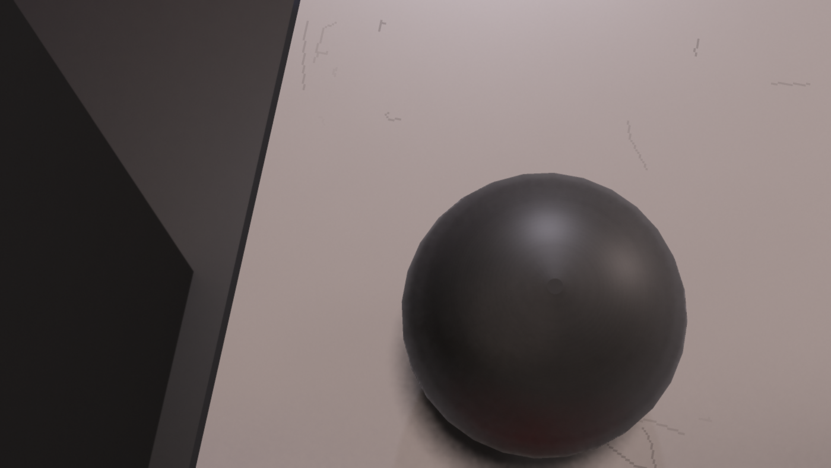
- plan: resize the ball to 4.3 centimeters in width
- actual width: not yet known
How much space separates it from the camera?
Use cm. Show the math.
Real size ≈ 6.4 cm
Opposite edges: (419, 382), (668, 248)
Apparent size = √((668 − 419)² + (382 − 248)²) = 283 px
Focal length ≈ 1570 px
Depth = focal length × real size / apparent size = 1570 × 6.4 / 283 = 35.5 cm
